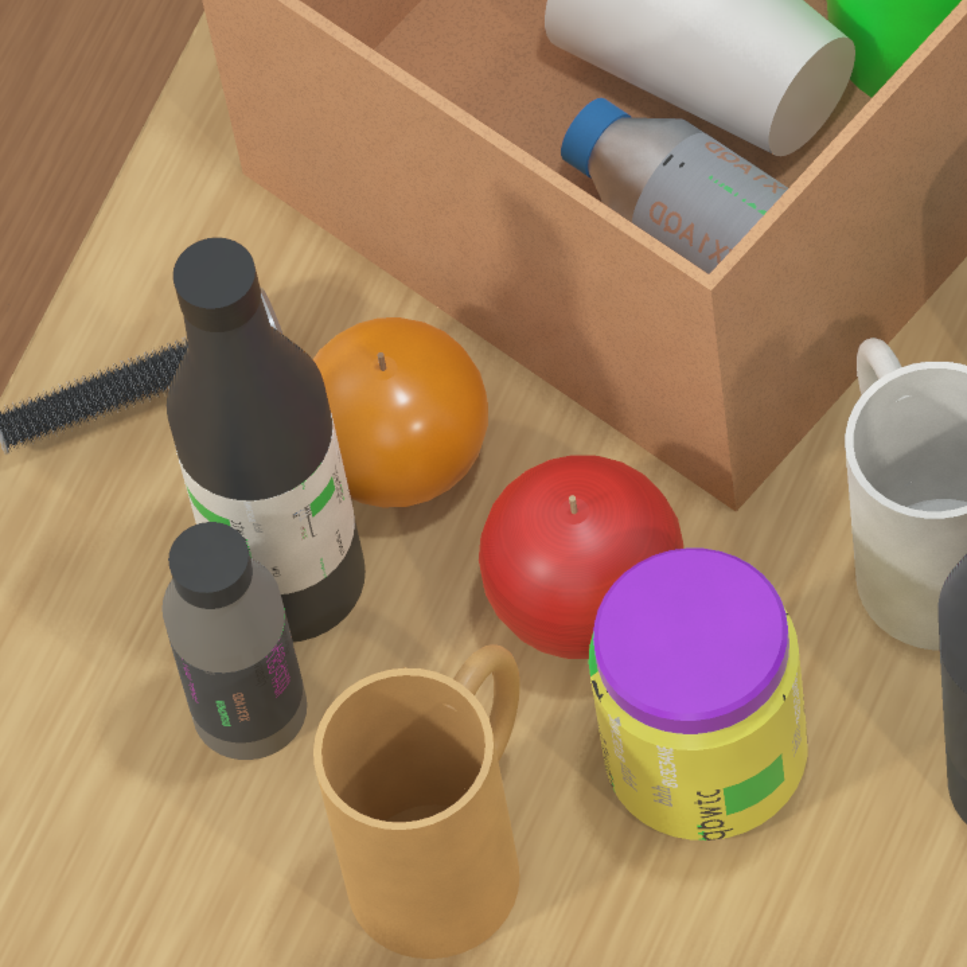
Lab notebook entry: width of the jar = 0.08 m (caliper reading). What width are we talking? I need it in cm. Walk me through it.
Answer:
Physical size: about 8.0 cm (given)
Answer: 8.0 cm
